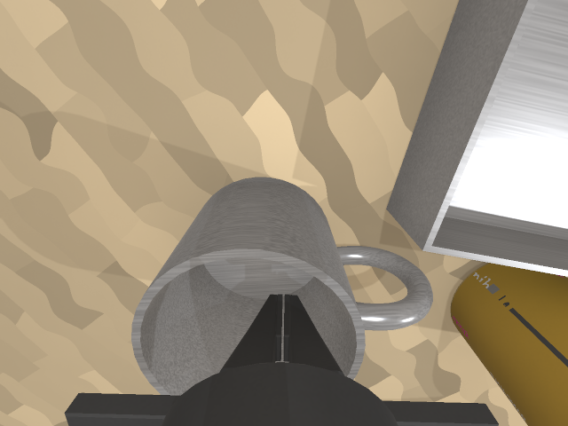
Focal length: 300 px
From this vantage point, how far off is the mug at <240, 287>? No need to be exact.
Approximately 19 cm
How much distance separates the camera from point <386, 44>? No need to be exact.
Approximately 14 cm
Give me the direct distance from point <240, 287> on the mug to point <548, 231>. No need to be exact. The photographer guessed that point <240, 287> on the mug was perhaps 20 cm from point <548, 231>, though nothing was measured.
Approximately 18 cm
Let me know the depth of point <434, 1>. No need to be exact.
Approximately 13 cm
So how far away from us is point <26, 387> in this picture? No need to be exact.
Approximately 22 cm
